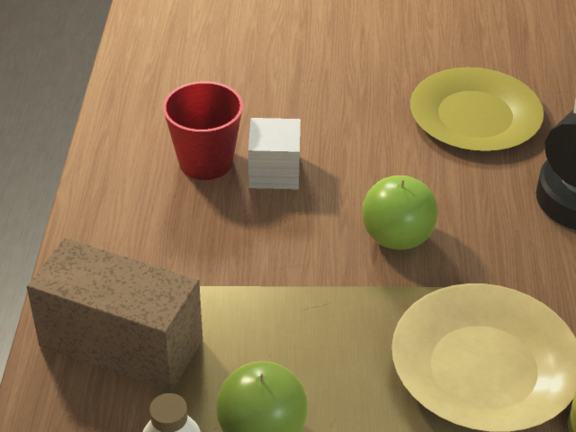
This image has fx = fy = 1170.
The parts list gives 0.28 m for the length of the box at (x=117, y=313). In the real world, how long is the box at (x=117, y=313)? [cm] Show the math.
Real span = 28.0 cm (as stated)
No estimate is needed, so the answer is 28.0 cm.
